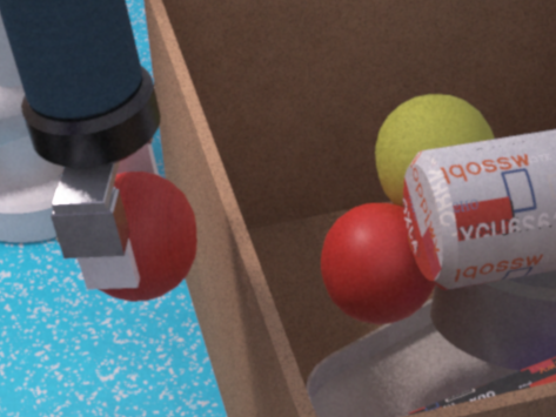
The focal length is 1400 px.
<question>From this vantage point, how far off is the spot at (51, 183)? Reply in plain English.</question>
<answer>101.2 cm, roughly.</answer>
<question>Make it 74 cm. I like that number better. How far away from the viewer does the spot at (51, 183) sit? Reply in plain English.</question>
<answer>That's 101.2 cm.</answer>
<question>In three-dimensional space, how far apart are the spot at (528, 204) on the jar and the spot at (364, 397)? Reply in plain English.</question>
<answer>Approximately 21.4 cm.</answer>
